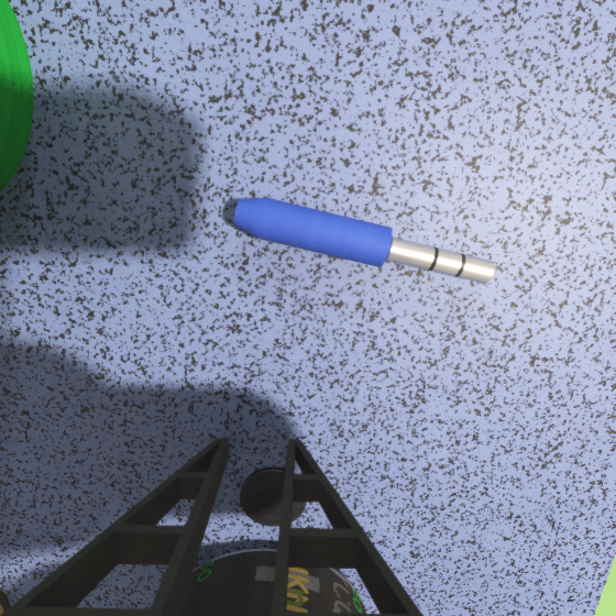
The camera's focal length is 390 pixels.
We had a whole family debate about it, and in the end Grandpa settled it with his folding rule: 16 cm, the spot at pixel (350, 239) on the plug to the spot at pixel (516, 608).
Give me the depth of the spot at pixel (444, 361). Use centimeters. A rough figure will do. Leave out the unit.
12
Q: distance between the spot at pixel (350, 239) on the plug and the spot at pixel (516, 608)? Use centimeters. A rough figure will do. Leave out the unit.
16
